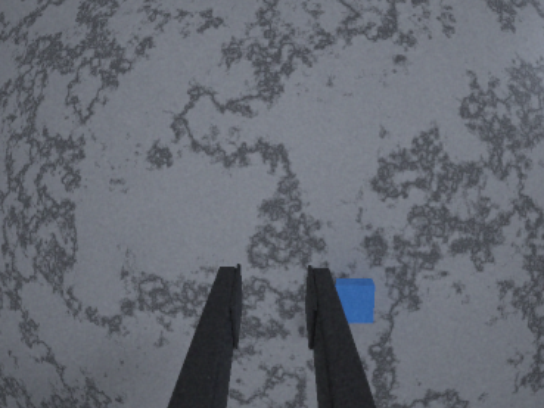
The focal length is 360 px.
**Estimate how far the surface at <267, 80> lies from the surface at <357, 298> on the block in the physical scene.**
Roughly 0.141 m

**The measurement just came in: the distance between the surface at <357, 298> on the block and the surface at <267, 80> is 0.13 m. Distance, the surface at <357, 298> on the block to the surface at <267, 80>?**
0.13 m

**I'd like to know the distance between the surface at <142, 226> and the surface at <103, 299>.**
Roughly 0.06 m

